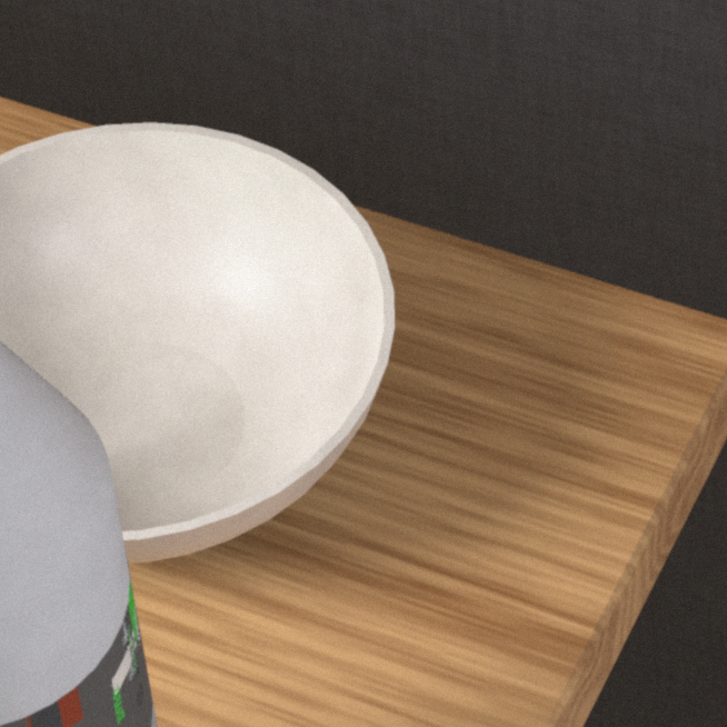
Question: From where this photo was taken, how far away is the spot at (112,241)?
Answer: 106.9 centimeters.

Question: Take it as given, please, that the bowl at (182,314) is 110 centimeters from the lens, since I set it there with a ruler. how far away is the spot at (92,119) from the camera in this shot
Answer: 158 centimeters.

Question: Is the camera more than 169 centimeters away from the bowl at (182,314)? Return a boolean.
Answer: False

